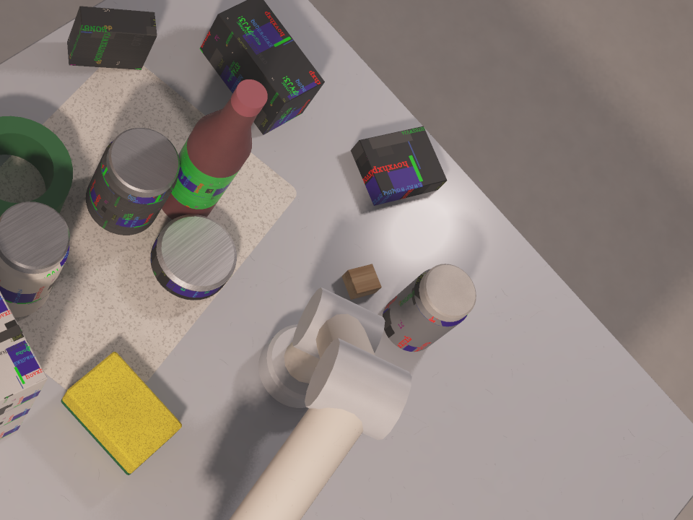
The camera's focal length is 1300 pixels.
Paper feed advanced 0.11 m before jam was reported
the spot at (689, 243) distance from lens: 2.88 m
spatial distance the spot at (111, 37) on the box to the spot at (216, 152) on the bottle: 0.21 m
